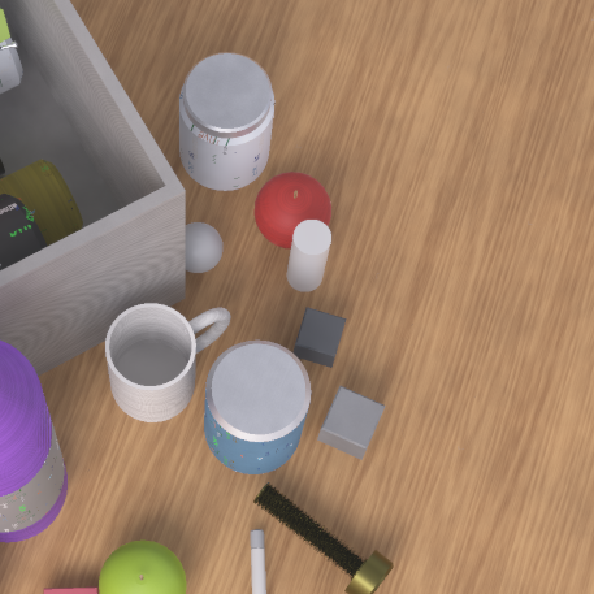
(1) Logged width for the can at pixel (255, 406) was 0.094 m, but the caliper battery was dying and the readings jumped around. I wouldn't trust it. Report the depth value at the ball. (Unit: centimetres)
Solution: 125.1 centimeters
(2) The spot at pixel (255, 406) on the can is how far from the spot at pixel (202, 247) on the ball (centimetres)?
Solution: 16.6 centimeters
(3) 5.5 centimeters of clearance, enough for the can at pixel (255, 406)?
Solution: no
